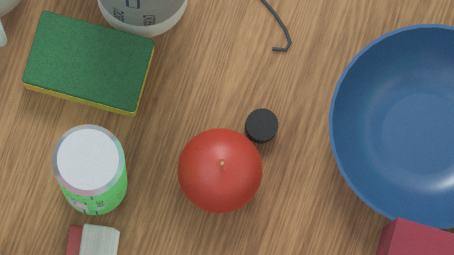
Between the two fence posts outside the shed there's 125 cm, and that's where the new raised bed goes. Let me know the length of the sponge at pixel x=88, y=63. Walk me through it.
Distance from the camera ~ 118.6 cm
Edges: (31, 48), (145, 79)
Span in pixels = sqrt((145 - 31)**2 + (79 - 48)**2) = 118 px
Focal length ~ 1480 px
Real span = distance from the camera * span in pixels / focal length = 118.6 * 118 / 1480 = 9.5 cm
